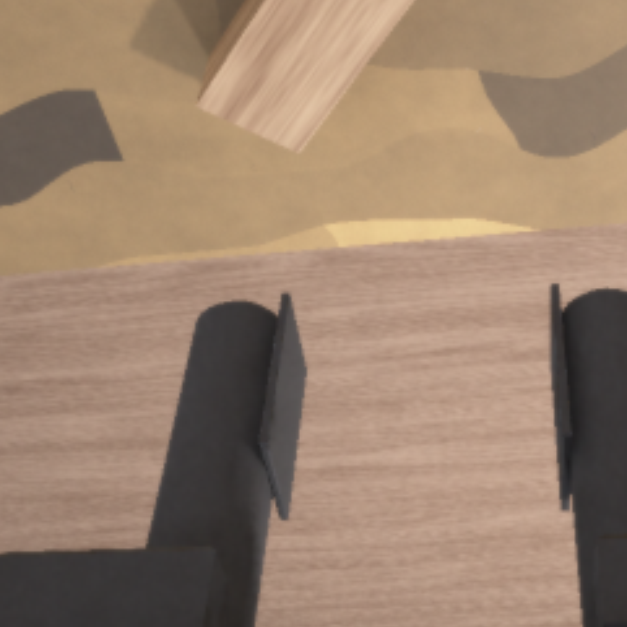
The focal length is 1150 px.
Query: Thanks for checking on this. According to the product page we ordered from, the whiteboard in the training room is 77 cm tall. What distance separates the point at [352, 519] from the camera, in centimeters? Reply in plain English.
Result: It's about 196.3 centimeters away.
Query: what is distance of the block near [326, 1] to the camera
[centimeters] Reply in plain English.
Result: Maybe 42.5 centimeters.
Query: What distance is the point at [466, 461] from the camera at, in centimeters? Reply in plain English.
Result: Approximately 181.6 centimeters.
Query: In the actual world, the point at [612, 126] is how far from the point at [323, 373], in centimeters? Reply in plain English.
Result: Around 119.1 centimeters, point to point.
